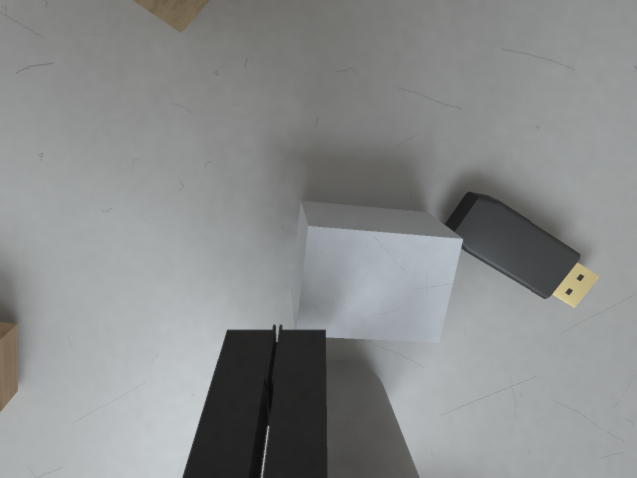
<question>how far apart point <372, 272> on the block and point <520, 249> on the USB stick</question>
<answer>about 4.8 cm</answer>
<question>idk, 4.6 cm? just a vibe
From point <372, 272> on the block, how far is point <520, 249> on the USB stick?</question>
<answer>about 4.8 cm</answer>
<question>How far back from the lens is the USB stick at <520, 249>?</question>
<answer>about 12.5 cm</answer>
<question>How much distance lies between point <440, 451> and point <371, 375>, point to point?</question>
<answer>about 4.7 cm</answer>
